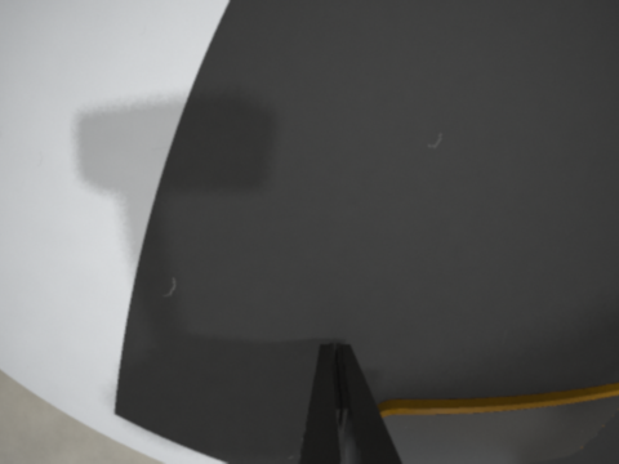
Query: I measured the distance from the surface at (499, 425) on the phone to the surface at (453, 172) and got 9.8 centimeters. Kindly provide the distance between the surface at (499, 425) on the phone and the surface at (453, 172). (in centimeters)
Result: 9.8 cm.
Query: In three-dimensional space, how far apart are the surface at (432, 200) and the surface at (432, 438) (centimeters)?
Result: 9.1 cm.
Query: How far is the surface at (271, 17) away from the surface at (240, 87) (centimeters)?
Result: 1.5 cm.
